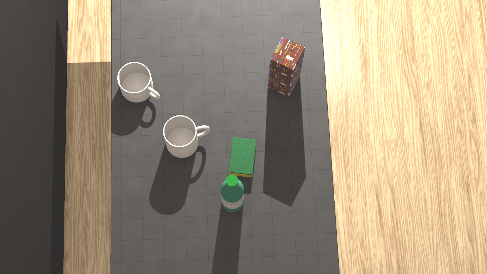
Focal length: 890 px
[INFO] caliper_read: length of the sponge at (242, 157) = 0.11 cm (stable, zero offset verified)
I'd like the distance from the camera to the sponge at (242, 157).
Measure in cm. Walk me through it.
0.11 cm can't be right, so I'll go by the picture.
Actual span ~ 10.6 cm
Edge pixels: (240, 176), (244, 138)
Span in pixels = sqrt((244 - 240)**2 + (176 - 138)**2) = 38 px
Depth = focal length * actual span / span in pixels = 890 * 10.6 / 38 = 248.3 cm
